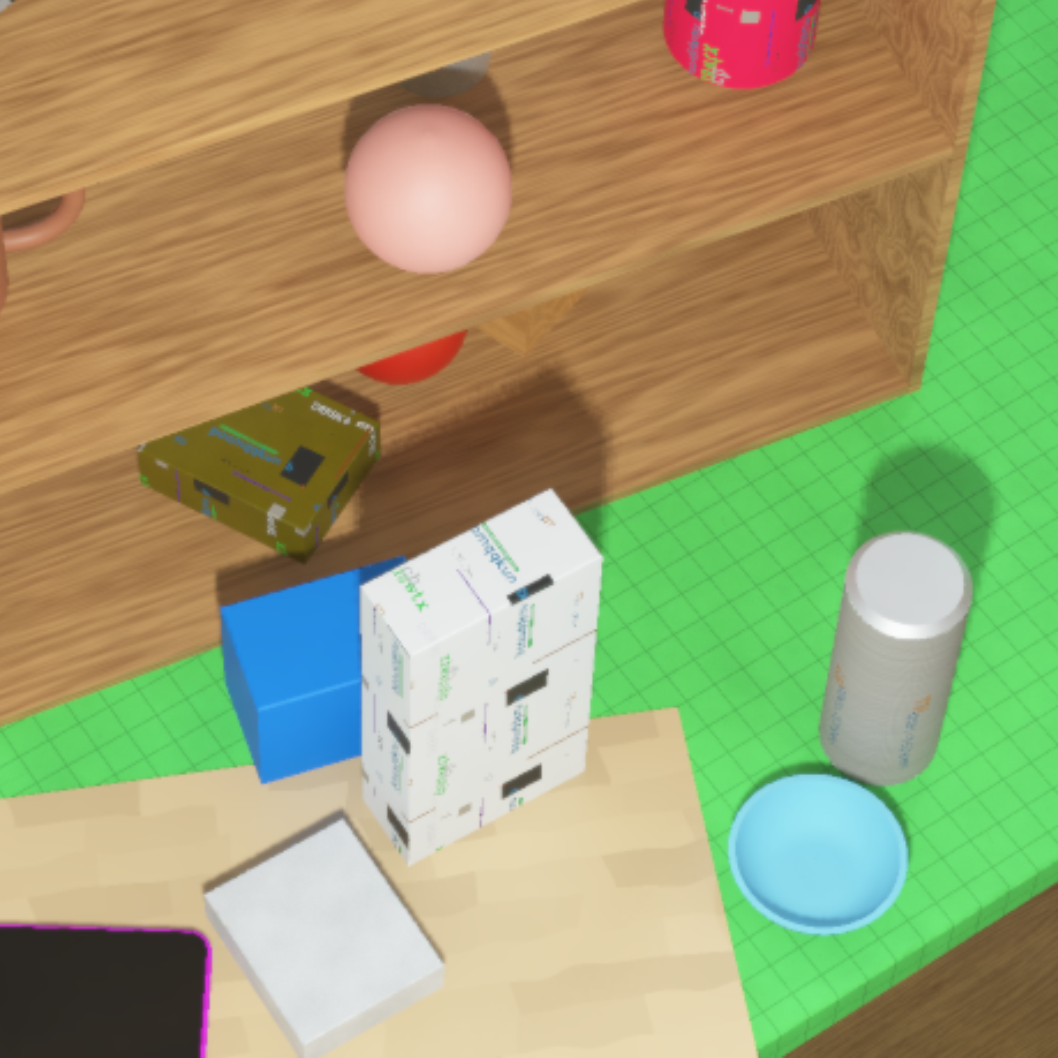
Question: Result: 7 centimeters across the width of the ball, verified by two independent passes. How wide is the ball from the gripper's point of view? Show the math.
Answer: Actual size ~ 7.0 cm (from the question)
There's nothing to calculate: the width is 7.0 cm.
